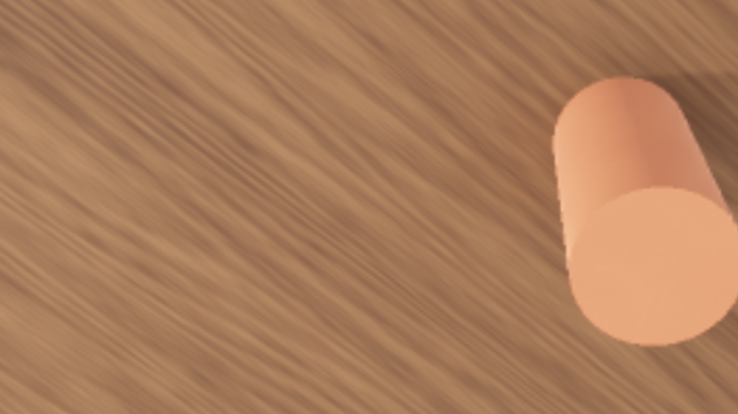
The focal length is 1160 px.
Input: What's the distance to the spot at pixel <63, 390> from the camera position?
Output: approximately 0.379 meters
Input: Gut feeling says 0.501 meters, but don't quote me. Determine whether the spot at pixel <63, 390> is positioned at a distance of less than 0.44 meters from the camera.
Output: yes
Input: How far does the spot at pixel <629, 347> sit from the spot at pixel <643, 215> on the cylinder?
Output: approximately 0.118 meters
